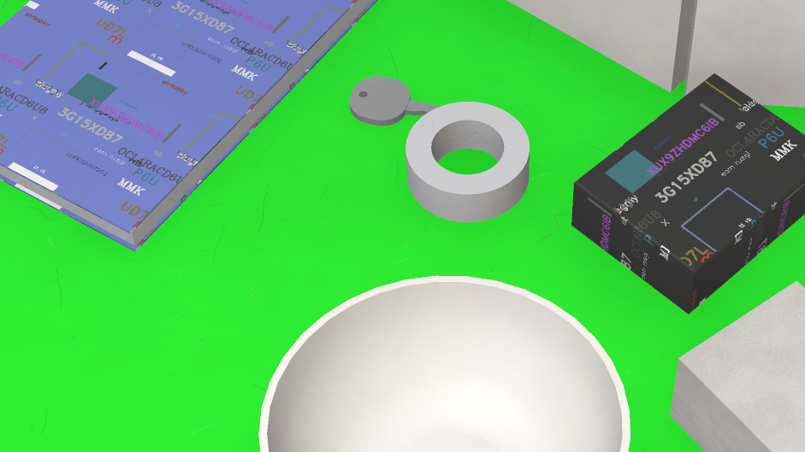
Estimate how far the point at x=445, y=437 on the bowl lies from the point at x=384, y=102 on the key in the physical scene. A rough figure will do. That's roughly 0.18 m.
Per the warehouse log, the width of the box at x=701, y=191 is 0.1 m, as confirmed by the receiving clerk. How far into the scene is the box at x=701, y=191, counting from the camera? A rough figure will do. 0.75 m from the camera.
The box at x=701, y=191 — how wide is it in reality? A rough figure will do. 0.1 m, as you mentioned.
